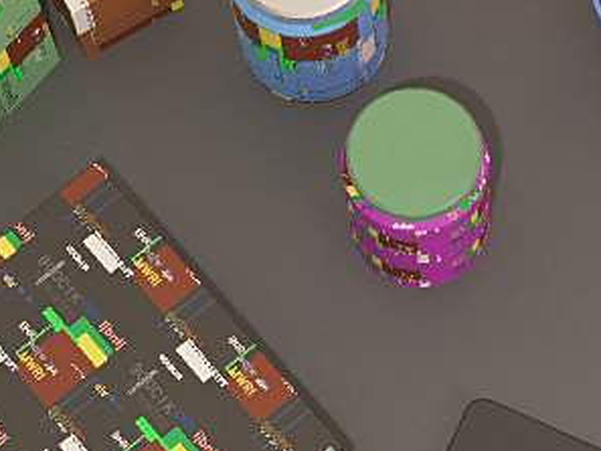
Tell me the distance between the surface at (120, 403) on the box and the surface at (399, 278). About 0.6 ft.
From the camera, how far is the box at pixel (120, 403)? The depth is 5.5 ft.
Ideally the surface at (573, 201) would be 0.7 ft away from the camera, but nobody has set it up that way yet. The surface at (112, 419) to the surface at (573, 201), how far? Approximately 1 ft.
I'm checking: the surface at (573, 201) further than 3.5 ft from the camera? yes
